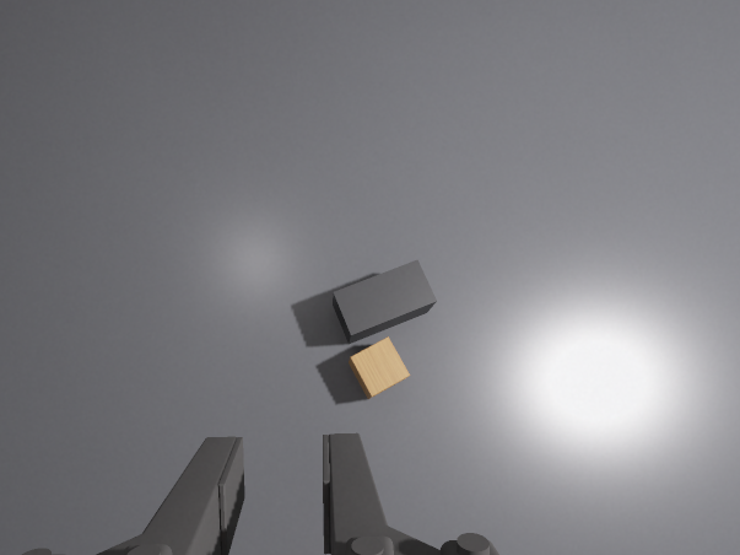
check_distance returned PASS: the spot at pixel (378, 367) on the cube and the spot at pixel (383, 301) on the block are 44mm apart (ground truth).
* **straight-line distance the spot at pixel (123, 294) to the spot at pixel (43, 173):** 121mm
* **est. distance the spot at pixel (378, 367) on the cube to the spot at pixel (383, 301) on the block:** 44mm
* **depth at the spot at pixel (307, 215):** 411mm
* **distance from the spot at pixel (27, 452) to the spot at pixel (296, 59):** 361mm
